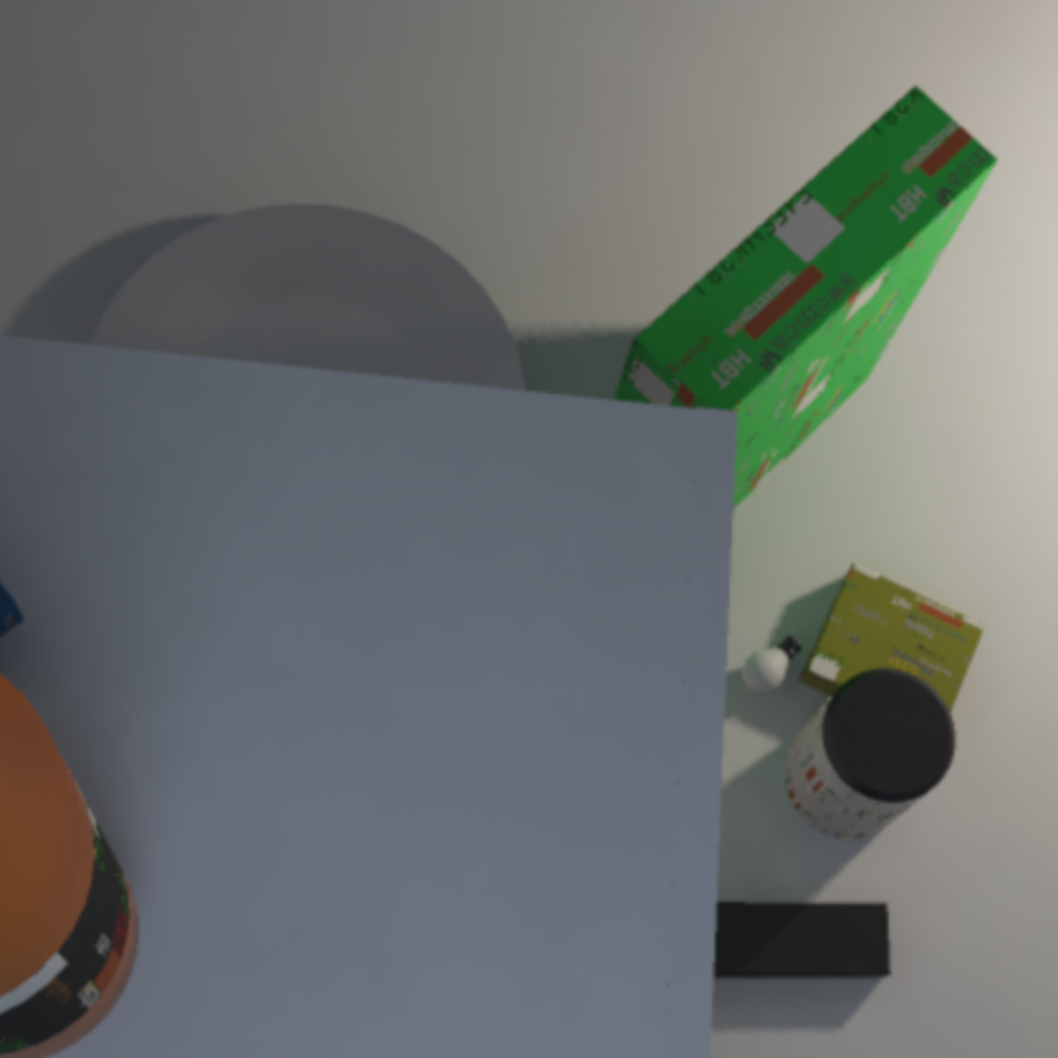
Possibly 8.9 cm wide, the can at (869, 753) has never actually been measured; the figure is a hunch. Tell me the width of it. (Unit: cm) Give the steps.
Distance ≈ 112.1 cm
Opposite edges: (823, 707), (916, 800)
Size in pixels = √((916 − 823)² + (800 − 707)²) = 132 px
Focal length ≈ 2110 px
Real size = distance × size in pixels ÷ focal length = 112.1 × 132 ÷ 2110 = 7.0 cm
